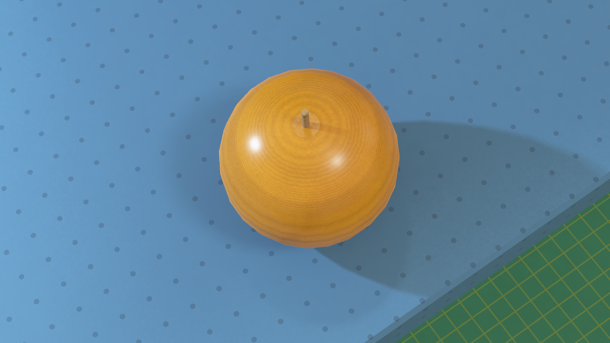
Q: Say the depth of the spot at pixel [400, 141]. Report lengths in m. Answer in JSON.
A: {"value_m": 0.426}
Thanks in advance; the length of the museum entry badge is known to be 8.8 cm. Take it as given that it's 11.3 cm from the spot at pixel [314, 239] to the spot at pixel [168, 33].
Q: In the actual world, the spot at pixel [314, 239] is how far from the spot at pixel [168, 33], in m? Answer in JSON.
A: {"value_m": 0.113}
